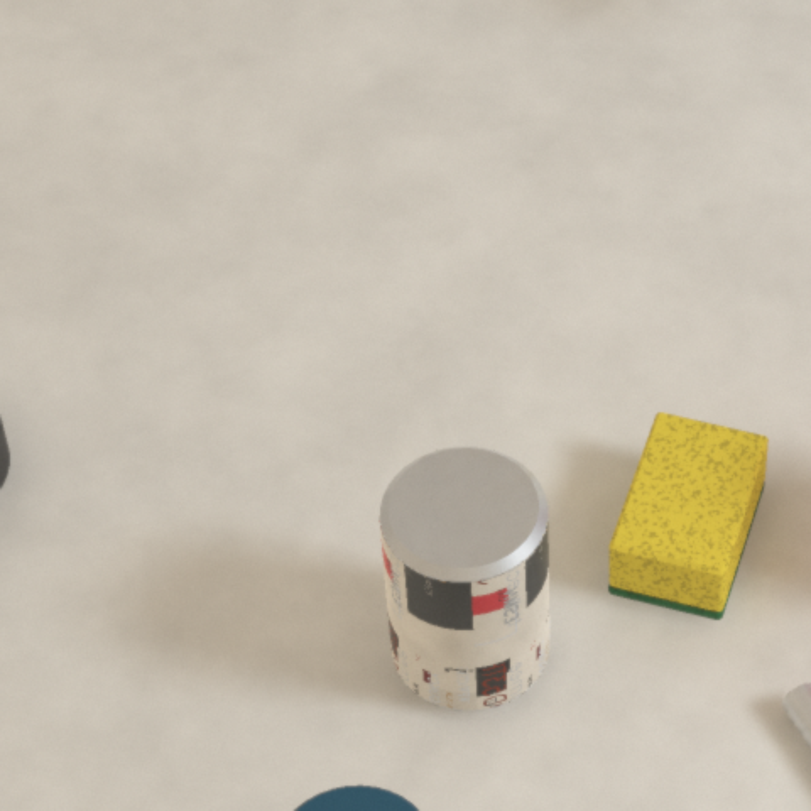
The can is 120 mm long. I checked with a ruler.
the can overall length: 120 mm.
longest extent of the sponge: 88 mm.
